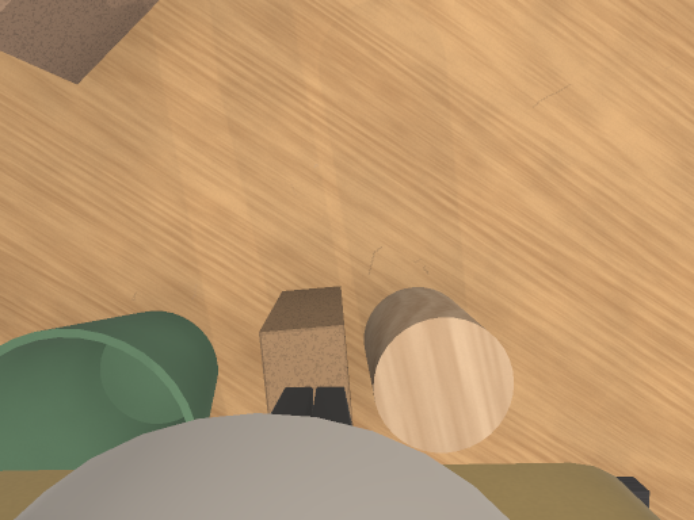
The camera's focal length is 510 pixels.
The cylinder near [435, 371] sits 19.4 cm from the camera.
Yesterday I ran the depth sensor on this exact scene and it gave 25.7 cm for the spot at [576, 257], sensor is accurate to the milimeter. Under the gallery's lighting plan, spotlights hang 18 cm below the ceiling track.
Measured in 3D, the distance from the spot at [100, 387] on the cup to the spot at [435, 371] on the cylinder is 16.9 cm.
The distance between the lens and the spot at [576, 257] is 25.7 cm.
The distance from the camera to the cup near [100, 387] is 25.3 cm.
